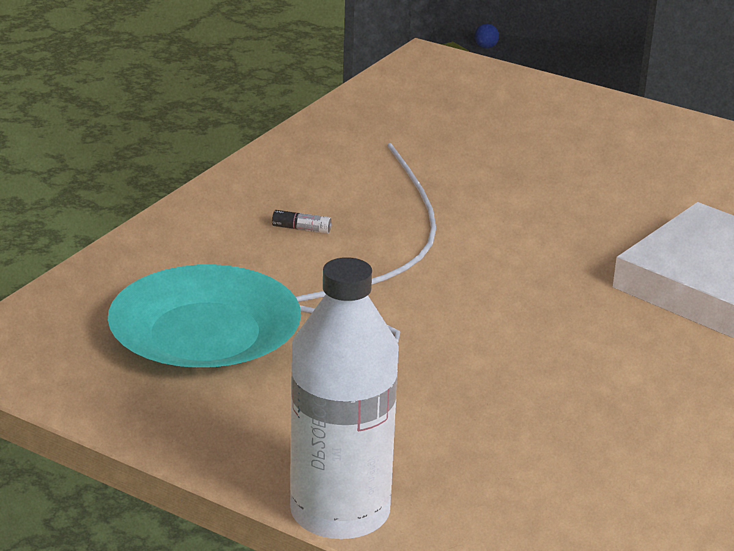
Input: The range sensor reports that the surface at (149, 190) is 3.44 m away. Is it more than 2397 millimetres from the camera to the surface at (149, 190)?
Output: Yes.
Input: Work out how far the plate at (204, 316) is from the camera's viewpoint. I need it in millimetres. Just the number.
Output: 1254
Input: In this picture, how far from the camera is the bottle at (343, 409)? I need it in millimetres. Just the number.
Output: 984
